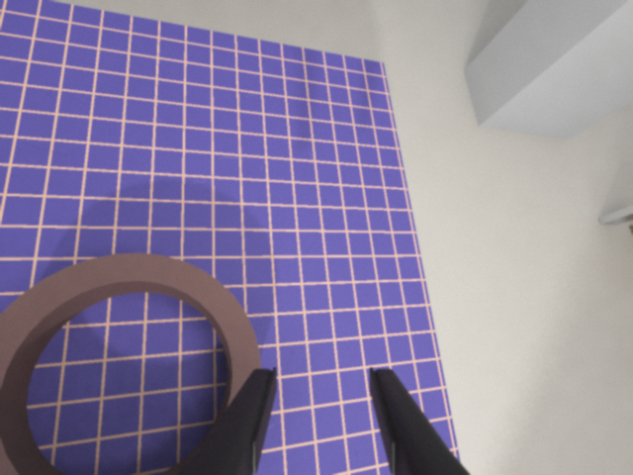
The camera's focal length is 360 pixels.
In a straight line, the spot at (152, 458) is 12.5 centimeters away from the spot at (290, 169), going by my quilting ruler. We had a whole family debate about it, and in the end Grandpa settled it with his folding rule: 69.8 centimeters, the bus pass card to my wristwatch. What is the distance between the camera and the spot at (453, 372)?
93.9 centimeters

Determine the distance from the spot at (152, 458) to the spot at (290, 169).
12.5 centimeters

